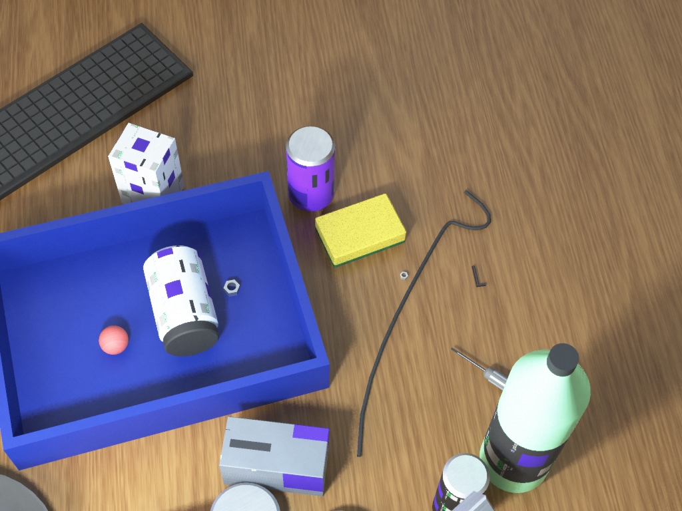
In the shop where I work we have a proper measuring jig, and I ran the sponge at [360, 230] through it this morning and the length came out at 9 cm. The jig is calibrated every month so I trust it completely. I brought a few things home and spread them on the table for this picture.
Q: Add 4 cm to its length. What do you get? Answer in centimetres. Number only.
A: 13
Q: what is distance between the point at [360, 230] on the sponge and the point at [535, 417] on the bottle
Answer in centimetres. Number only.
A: 35
